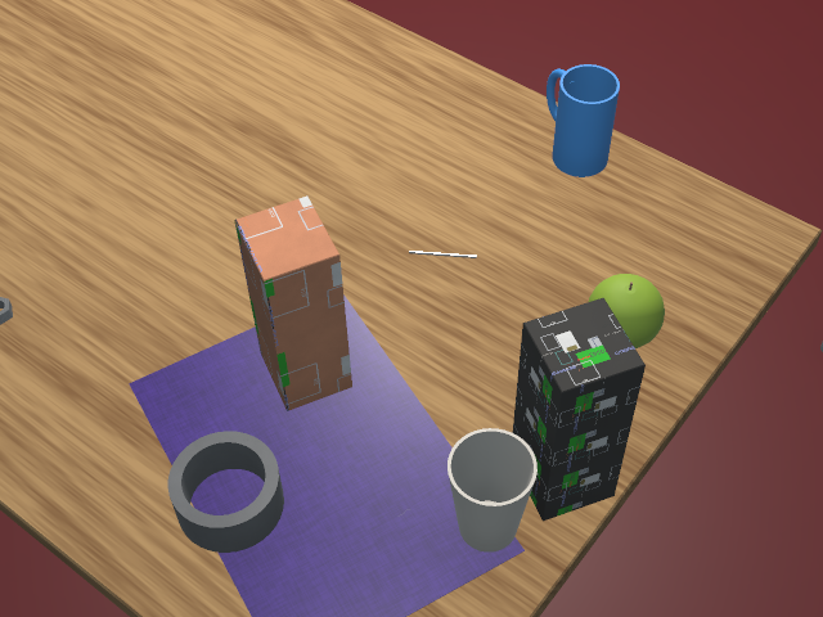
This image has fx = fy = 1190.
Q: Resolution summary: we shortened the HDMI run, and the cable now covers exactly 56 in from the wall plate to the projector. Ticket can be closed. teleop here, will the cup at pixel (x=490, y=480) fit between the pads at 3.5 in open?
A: yes
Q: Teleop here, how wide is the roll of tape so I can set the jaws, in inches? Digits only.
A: 3.8
